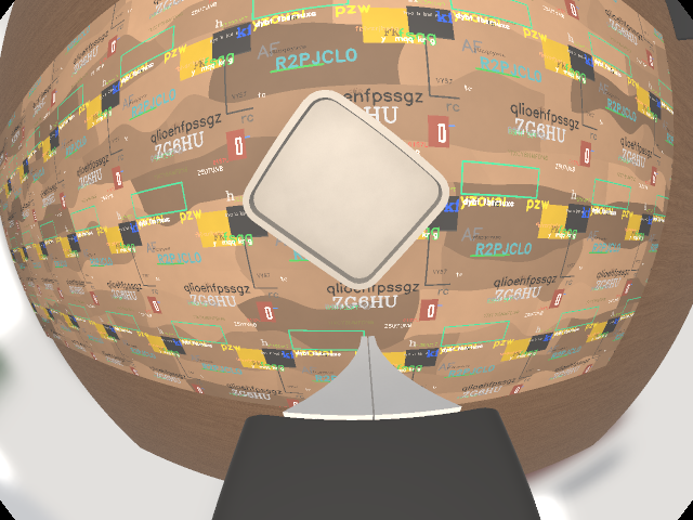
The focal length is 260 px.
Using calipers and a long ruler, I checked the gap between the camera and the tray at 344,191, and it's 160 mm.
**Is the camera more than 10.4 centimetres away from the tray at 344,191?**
Yes.

